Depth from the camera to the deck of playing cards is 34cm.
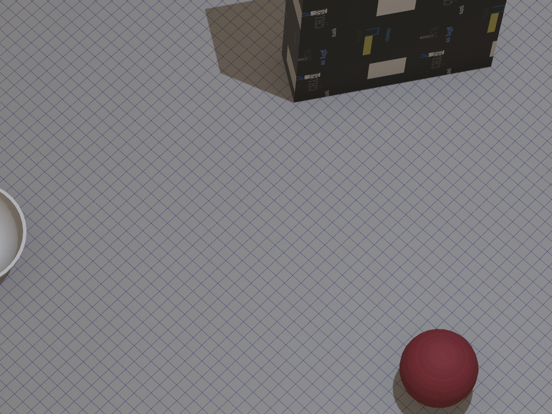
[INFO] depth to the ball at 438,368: 213cm.
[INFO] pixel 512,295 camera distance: 224cm.
